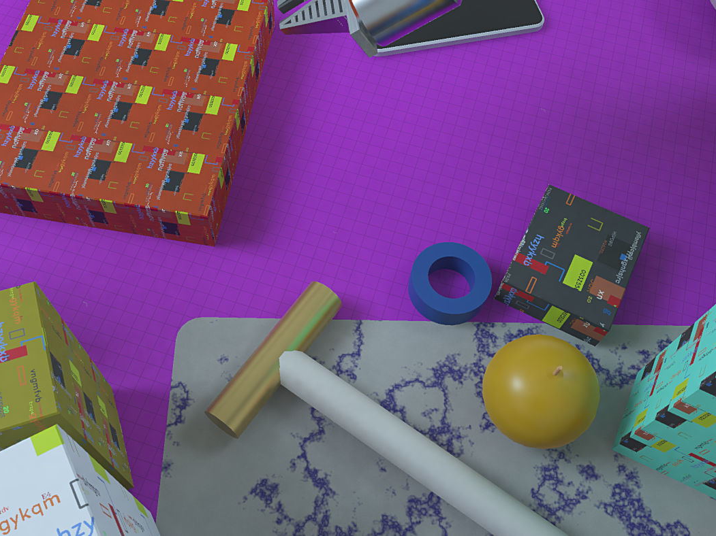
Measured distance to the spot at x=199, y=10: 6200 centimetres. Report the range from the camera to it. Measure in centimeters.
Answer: It looks closer to 58.3 centimetres, so I'd double-check that 6200 centimetres.
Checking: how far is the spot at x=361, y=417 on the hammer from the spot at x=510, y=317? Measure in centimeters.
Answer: 13.4 centimetres
